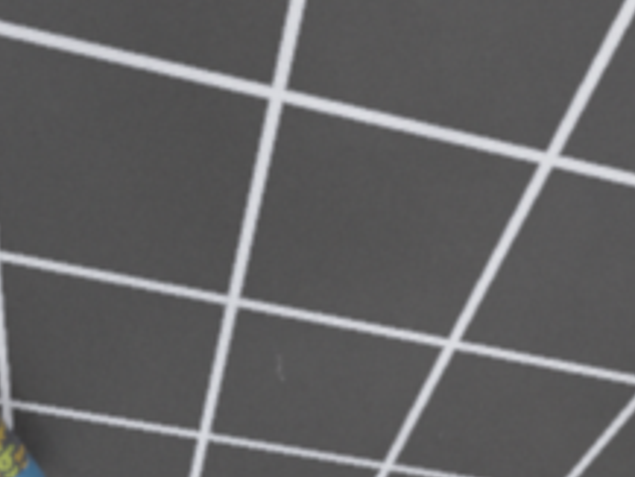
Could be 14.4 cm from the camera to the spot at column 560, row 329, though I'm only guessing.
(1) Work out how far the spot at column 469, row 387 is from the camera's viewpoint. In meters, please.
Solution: ~0.207 metres.
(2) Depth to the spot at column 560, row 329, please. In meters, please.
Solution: ~0.193 metres.
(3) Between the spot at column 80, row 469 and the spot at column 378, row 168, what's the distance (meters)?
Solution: ~0.142 metres.
